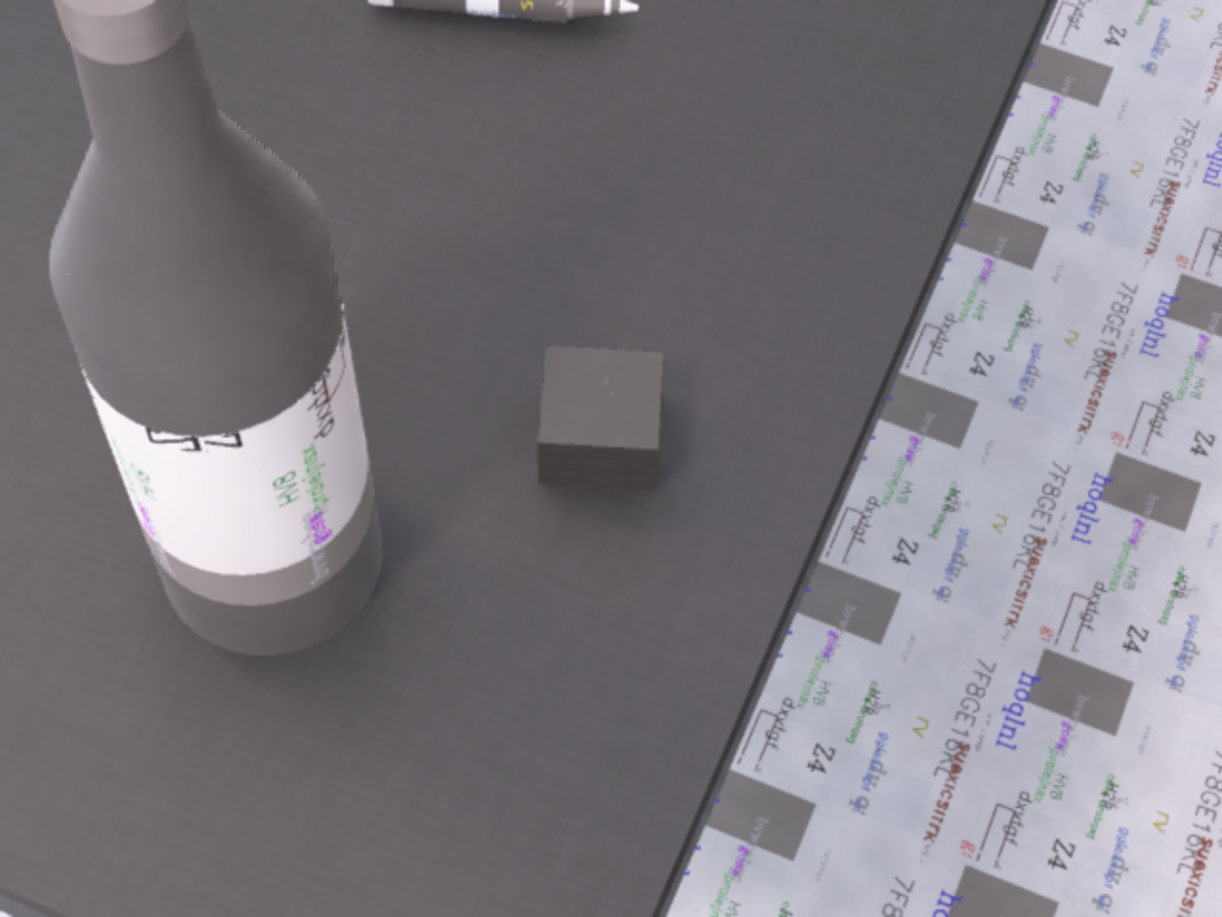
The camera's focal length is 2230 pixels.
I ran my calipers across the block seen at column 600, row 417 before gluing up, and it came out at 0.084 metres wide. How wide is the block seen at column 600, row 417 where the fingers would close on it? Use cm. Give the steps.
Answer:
Real size ≈ 8.4 cm, as given
There's nothing to calculate: the width is 8.4 cm.
